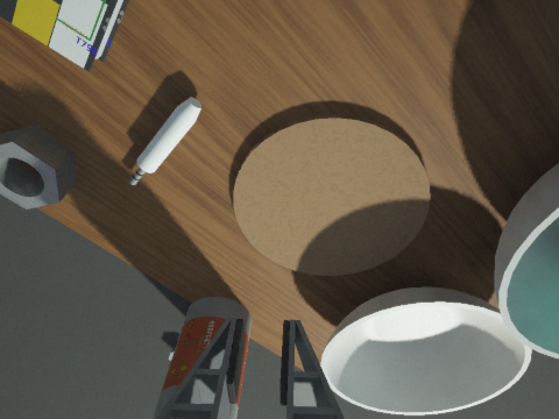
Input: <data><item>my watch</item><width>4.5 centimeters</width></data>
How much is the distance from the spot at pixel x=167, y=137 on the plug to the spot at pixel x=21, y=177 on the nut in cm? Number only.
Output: 7.9
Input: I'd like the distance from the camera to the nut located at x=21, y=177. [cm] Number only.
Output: 18.8
